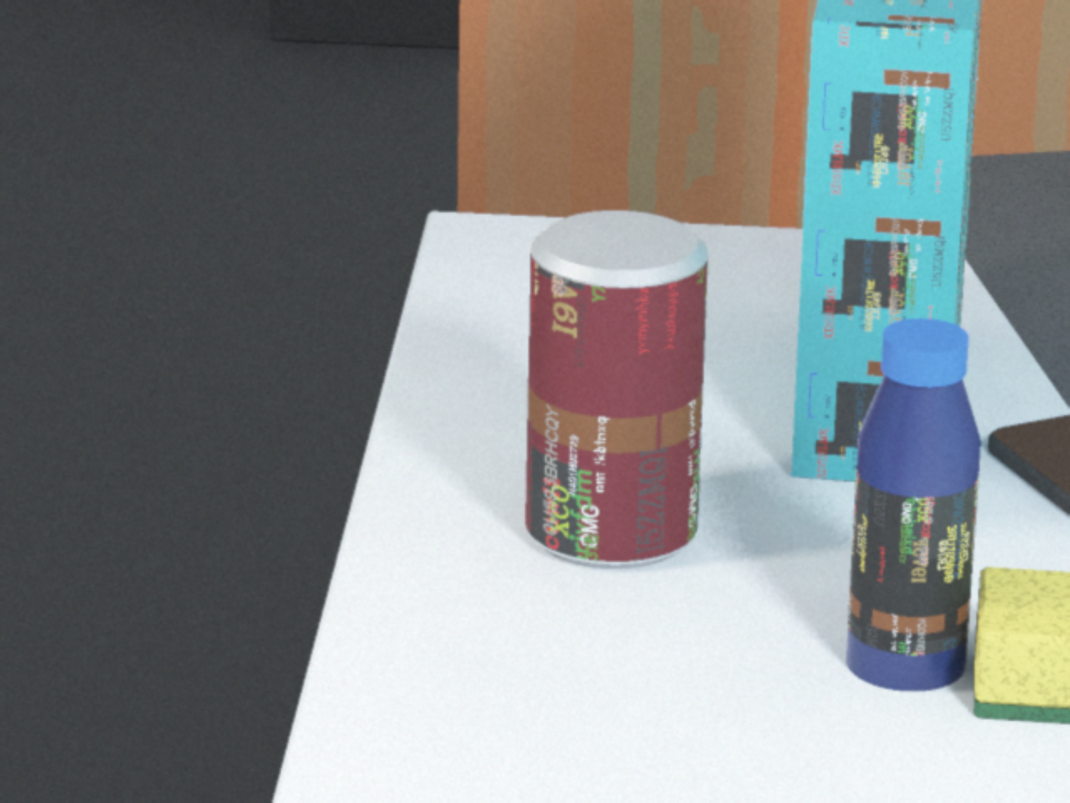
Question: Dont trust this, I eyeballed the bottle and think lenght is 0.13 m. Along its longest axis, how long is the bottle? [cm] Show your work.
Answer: Distance from the camera ≈ 154.2 cm
Edge pixels: (904, 691), (927, 319)
Span in the image = sqrt((927 - 904)^2 + (691 - 319)^2) = 373 px
Focal length ≈ 4350 px
Real span = distance from the camera * span in the image / focal length = 154.2 * 373 / 4350 = 13.2 cm
